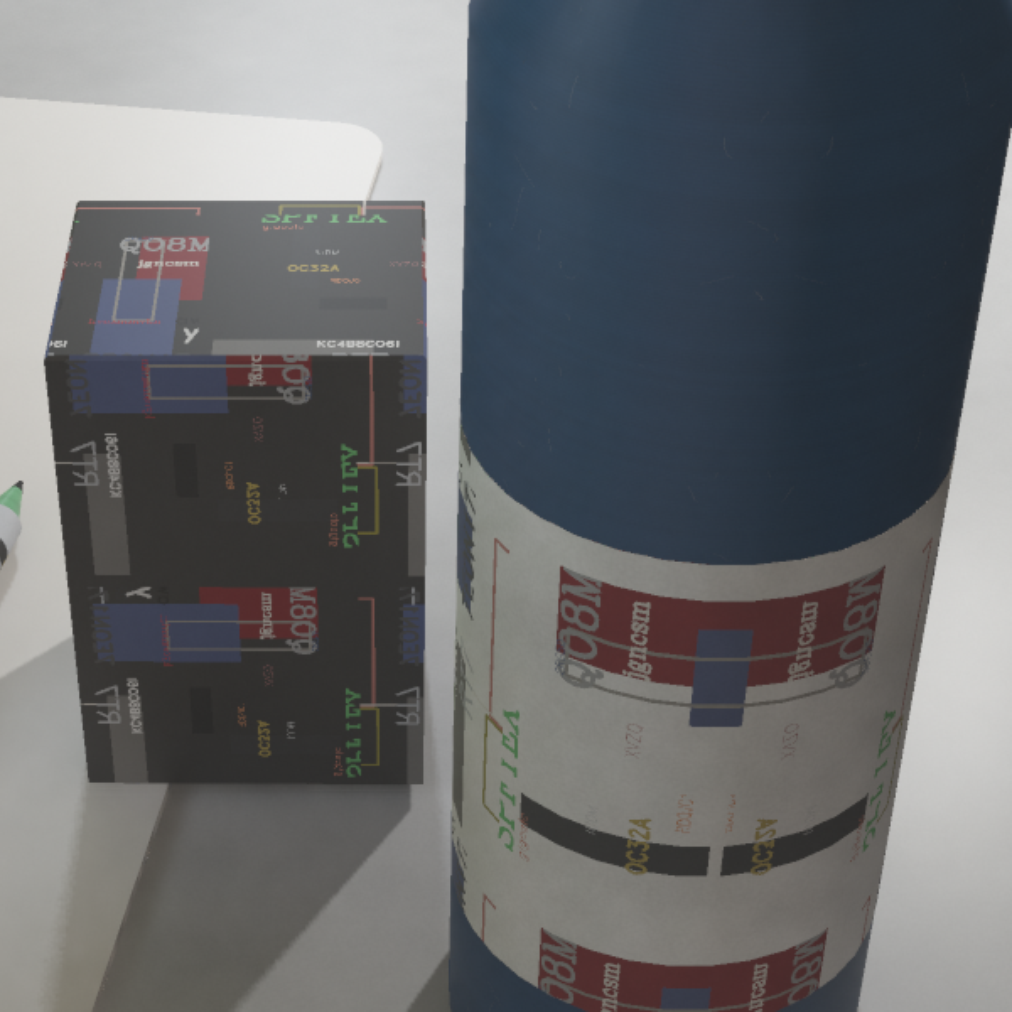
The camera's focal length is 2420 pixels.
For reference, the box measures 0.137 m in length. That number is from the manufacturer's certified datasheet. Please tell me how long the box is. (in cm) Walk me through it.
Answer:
Actual span = 13.7 cm (your figure)
Answer: 13.7 cm
